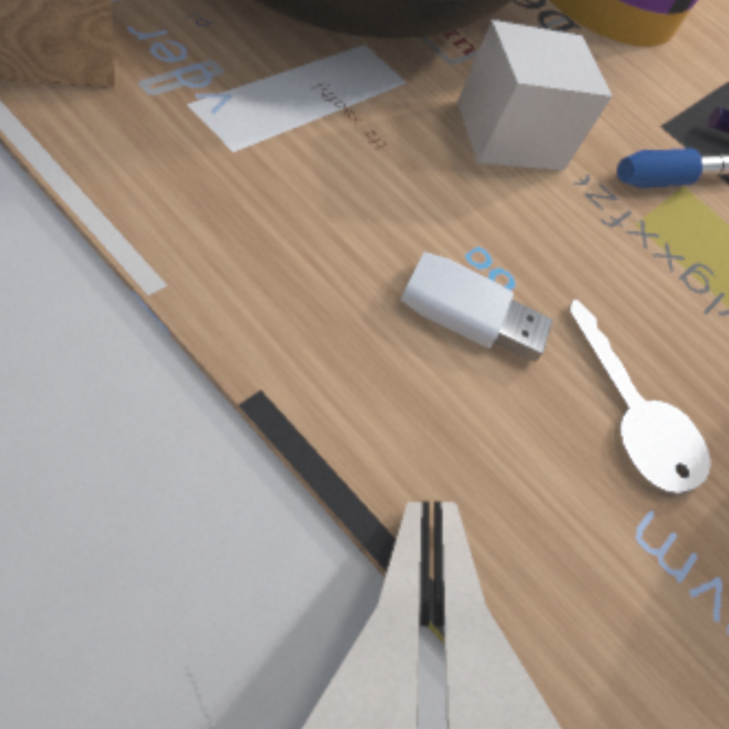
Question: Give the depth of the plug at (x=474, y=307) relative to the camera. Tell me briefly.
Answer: I'd say 16.8 centimeters.

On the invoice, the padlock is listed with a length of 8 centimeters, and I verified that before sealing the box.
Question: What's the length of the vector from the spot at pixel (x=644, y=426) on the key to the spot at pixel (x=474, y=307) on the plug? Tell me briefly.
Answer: The distance is about 5 centimeters.

